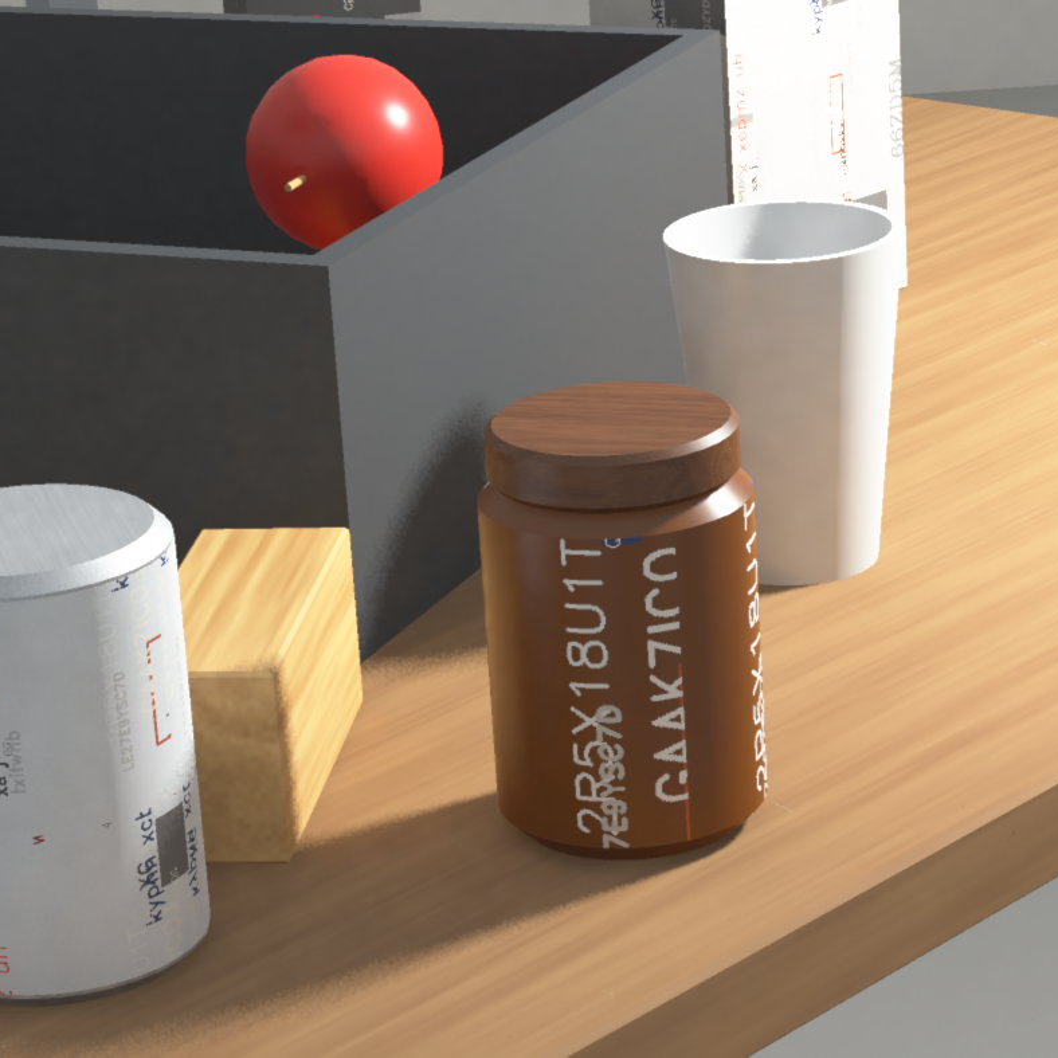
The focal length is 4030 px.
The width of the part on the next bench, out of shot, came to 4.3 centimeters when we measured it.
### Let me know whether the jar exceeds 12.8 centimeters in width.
Nope.

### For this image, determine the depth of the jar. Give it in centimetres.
99.7

